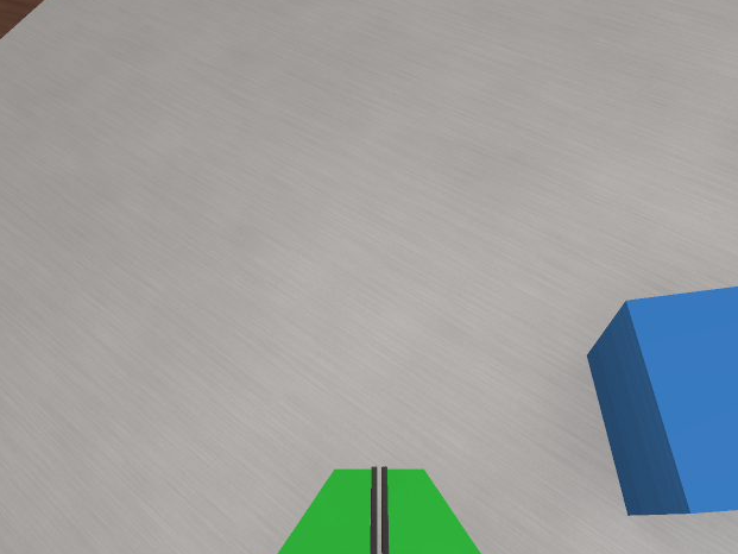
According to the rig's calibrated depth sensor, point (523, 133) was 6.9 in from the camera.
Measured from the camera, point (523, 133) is 6.9 in away.
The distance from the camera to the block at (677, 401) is 3.8 in.
